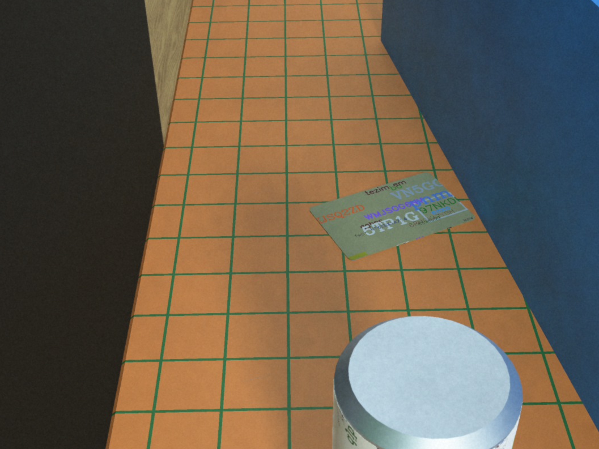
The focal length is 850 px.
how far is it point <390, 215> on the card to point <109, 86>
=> Approximately 719 mm
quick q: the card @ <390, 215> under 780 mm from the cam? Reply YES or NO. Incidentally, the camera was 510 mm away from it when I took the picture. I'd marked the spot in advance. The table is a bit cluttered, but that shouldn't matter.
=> YES
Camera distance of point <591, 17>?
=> Approximately 347 mm
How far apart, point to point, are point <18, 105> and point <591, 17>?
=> Approximately 551 mm
